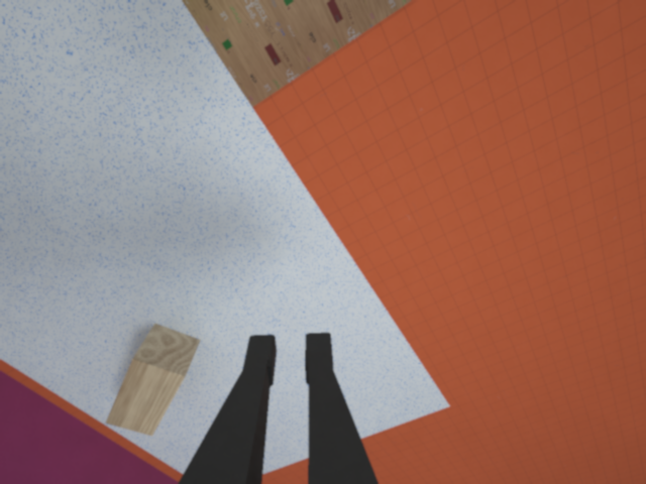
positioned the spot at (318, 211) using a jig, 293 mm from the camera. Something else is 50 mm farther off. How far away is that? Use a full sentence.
That comes to 343 mm.

